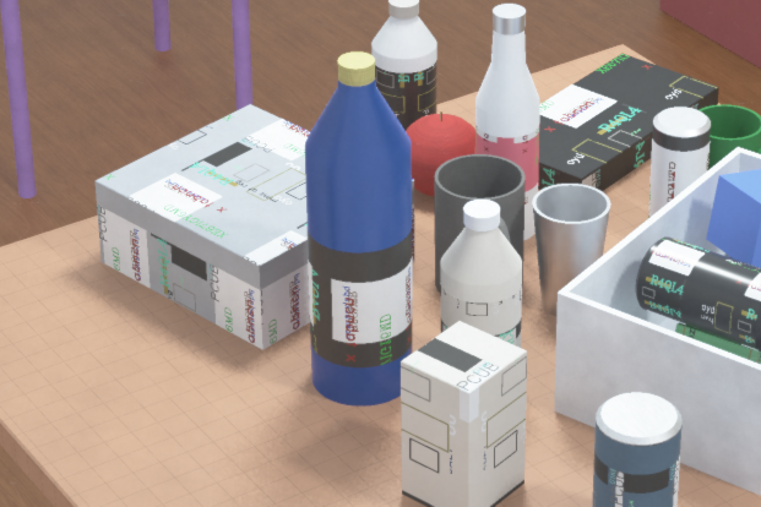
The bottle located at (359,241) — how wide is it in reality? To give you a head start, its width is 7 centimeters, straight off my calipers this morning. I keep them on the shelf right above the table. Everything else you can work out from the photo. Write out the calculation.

True size ~ 7.0 cm (given)
No estimate is needed, so the answer is 7.0 cm.
